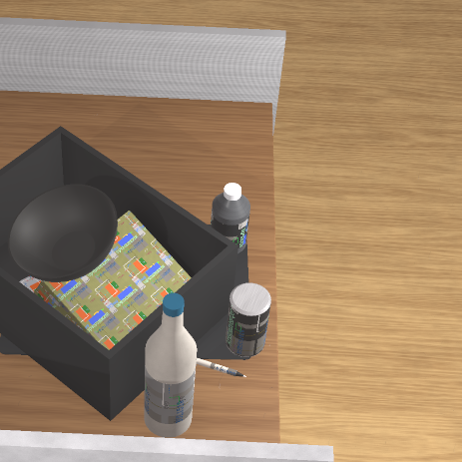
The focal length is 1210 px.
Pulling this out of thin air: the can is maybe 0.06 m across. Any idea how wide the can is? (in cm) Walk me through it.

Depth ≈ 192.9 cm
Edges: (227, 317), (268, 322)
Span in the image = √((268 - 227)² + (322 - 317)²) = 41 px
Actual span = depth · span in the image / focal length = 192.9 · 41 / 1210 = 6.5 cm
